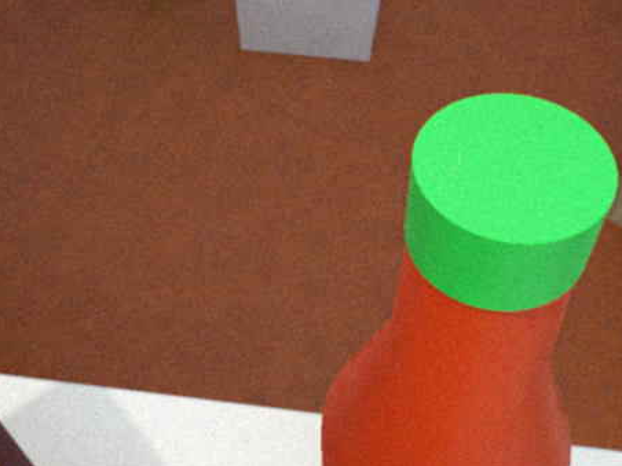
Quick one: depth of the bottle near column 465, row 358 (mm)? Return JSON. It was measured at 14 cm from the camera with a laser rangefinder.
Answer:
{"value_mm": 140}
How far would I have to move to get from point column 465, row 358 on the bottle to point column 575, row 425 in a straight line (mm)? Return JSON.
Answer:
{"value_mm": 1291}
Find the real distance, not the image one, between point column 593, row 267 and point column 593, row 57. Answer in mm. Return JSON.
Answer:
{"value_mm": 619}
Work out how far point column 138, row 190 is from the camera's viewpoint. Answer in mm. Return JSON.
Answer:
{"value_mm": 1670}
